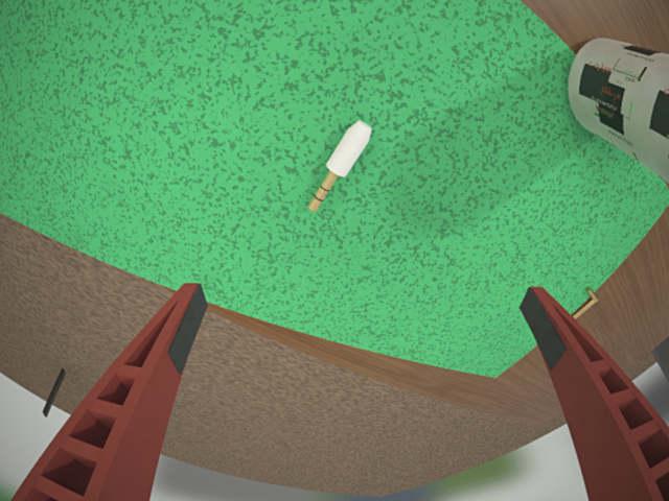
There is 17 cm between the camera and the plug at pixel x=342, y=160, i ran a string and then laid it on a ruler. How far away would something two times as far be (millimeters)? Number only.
340
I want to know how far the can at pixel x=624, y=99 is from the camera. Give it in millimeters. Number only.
102
